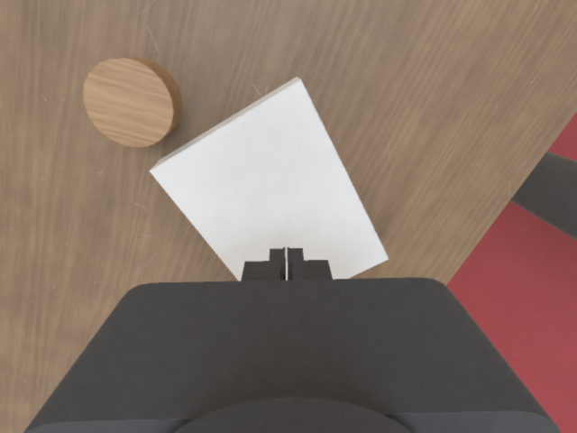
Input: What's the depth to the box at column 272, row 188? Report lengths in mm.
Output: 216 mm
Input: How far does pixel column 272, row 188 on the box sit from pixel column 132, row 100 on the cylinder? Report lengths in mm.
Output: 98 mm
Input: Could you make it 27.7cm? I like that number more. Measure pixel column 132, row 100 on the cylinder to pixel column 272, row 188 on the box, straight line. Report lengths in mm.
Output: 98 mm
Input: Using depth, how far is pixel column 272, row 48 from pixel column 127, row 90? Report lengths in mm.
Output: 91 mm
